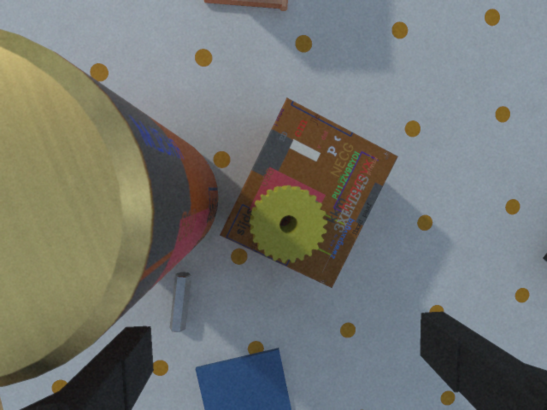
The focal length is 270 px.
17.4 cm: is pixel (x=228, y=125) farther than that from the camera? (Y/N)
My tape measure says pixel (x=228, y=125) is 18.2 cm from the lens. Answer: Y.
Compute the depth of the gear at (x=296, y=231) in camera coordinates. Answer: Approx. 11.8 cm.
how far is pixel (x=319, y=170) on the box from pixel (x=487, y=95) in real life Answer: Approx. 14.9 cm.
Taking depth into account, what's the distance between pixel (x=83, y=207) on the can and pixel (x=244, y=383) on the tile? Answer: Approx. 18.2 cm.
